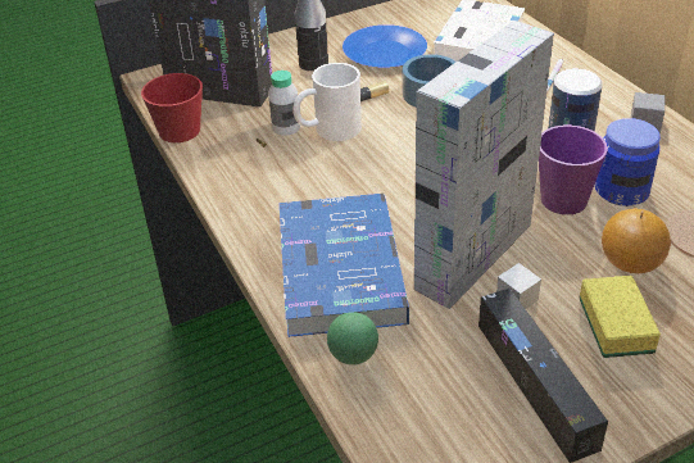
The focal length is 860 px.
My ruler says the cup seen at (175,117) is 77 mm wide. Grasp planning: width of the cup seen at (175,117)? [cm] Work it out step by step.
Physical size = 7.7 cm (as stated)
Answer: 7.7 cm
